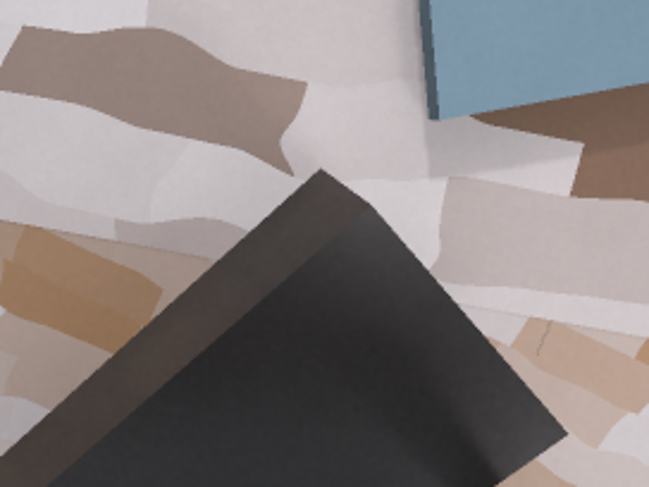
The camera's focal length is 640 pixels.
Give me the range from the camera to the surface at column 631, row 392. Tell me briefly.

Maybe 0.181 metres.

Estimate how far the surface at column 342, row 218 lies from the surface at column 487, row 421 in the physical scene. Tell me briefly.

Roughly 0.039 metres.

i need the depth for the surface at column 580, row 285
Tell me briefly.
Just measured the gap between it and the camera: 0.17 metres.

Using the given value, 0.17 metres.

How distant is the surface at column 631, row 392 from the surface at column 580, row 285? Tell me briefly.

Straight line: 0.033 metres.

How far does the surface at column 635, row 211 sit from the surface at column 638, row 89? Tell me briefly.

0.028 metres

